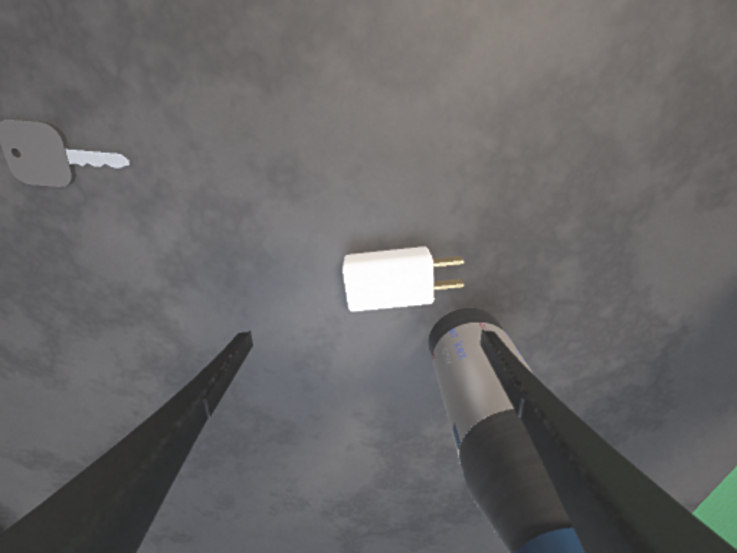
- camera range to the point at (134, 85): 142 mm
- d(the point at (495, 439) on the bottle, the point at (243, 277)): 139 mm
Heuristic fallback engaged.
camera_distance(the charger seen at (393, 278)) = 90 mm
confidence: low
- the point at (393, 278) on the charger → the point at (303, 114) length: 84 mm
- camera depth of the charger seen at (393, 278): 160 mm
